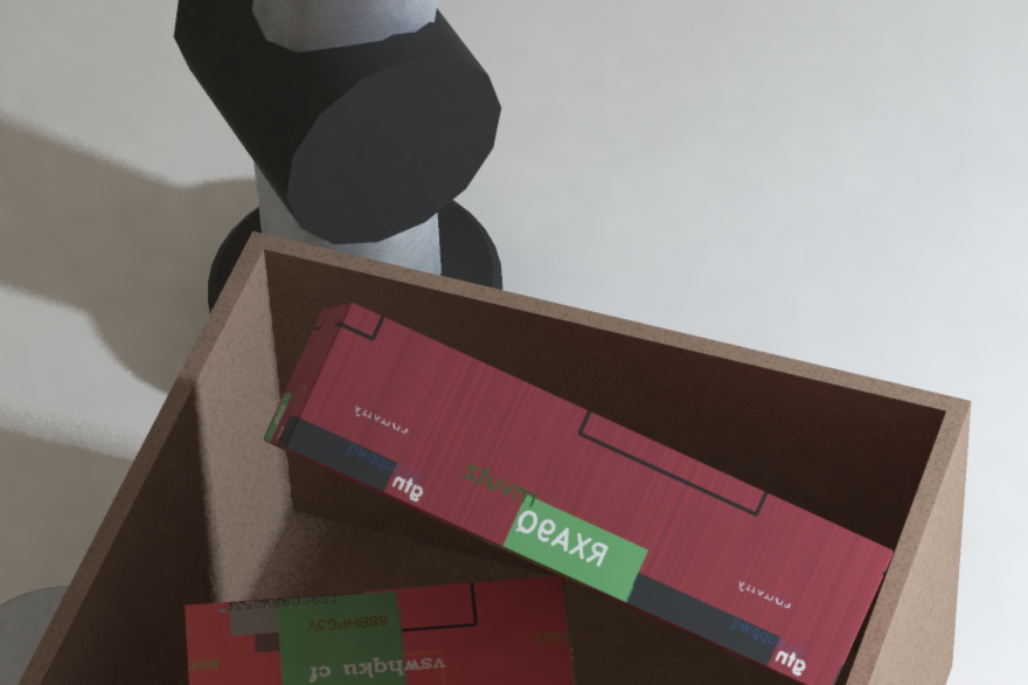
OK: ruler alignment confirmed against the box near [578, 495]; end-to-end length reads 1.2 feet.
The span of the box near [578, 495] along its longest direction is 1.2 feet.
